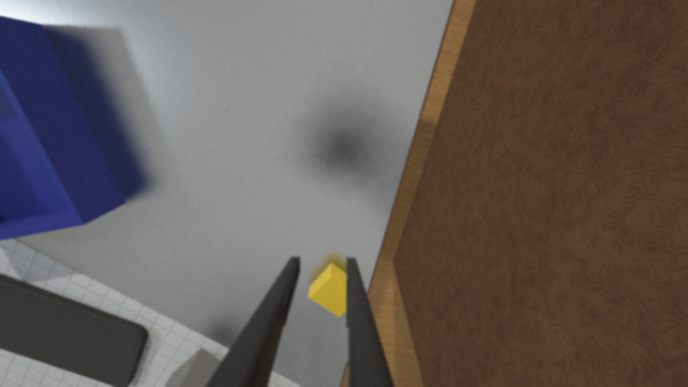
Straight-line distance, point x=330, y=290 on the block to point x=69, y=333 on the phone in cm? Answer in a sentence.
In the real scene, point x=330, y=290 on the block and point x=69, y=333 on the phone are separated by 22.3 centimetres, point to point.

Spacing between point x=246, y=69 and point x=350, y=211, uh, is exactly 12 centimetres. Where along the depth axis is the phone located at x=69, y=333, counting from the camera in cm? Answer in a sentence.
Relative to the camera, the phone located at x=69, y=333 sits at a depth of 25.6 centimetres.

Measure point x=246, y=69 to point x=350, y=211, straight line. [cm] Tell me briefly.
As the crow flies, point x=246, y=69 to point x=350, y=211 is 12 centimetres.

